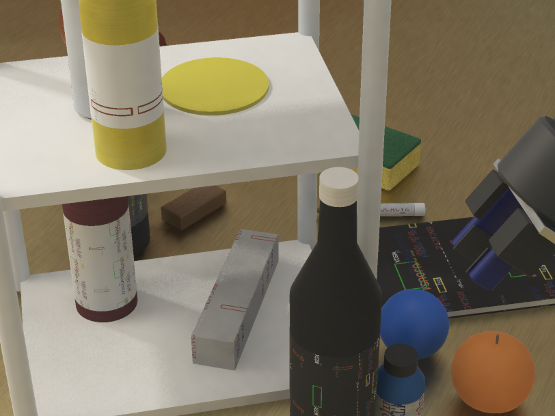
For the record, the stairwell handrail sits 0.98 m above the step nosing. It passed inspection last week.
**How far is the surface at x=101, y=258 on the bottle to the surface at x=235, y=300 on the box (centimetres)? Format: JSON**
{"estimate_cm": 13.8}

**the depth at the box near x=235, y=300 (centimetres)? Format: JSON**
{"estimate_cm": 119.2}

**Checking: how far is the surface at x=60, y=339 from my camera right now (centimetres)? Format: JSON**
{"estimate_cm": 120.2}

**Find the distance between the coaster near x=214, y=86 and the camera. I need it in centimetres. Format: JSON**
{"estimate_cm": 109.1}

